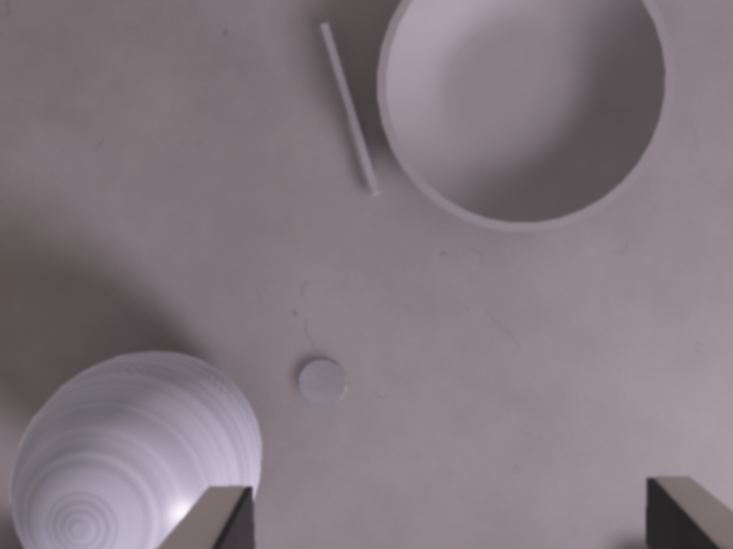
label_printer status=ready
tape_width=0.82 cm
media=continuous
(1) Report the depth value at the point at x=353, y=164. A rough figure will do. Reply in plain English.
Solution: 20 cm or so.
